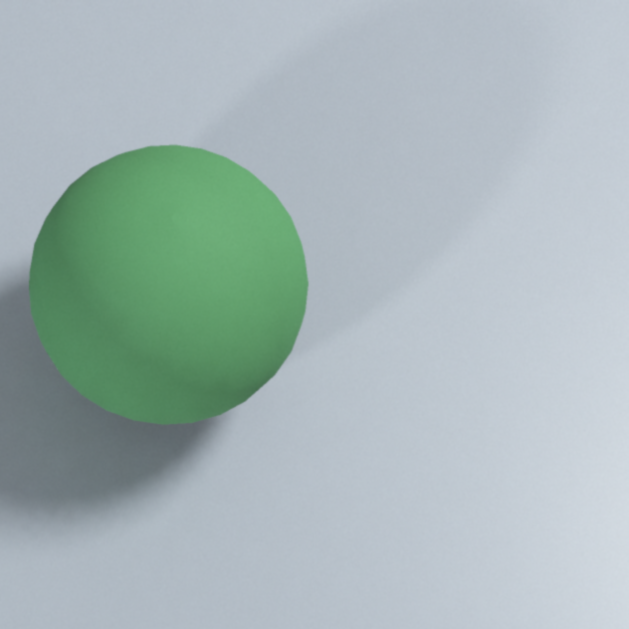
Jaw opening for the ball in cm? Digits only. 5.5
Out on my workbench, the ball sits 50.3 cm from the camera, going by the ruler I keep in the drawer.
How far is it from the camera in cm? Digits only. 50.3
